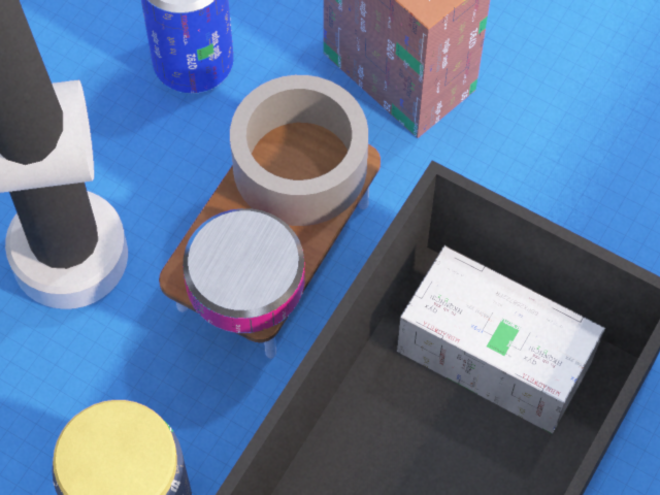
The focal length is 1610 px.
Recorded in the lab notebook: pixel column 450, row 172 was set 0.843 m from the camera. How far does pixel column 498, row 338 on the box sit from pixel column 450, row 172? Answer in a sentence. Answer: The Euclidean distance from pixel column 498, row 338 on the box to pixel column 450, row 172 measures 0.091 m.
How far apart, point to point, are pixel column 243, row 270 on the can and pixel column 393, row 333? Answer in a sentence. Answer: The vector from pixel column 243, row 270 on the can to pixel column 393, row 333 has a length of 0.107 m.
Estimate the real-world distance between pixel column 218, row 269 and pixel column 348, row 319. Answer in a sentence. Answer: The vector from pixel column 218, row 269 to pixel column 348, row 319 has a length of 0.074 m.
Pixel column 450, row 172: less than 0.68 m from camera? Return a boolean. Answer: false
